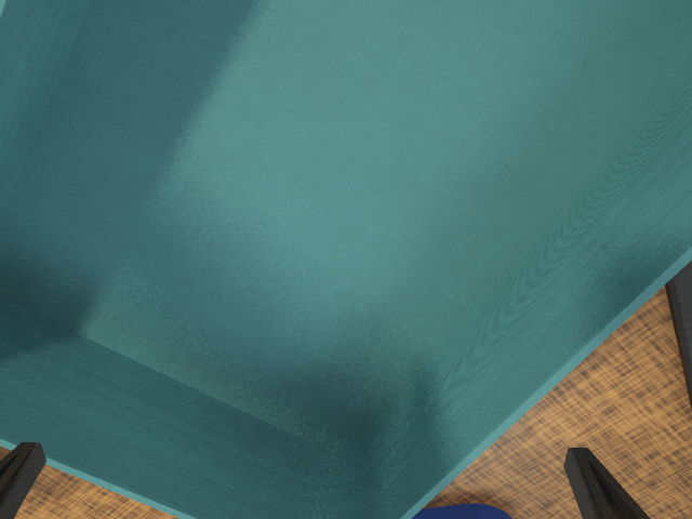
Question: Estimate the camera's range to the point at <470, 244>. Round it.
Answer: roughly 25 centimeters

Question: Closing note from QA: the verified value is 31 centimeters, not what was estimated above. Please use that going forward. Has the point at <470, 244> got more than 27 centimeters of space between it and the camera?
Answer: yes

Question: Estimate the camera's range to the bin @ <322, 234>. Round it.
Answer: roughly 31 centimeters

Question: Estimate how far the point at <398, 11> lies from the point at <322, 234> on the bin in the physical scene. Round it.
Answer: roughly 11 centimeters

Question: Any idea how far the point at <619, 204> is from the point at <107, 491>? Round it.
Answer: roughly 36 centimeters

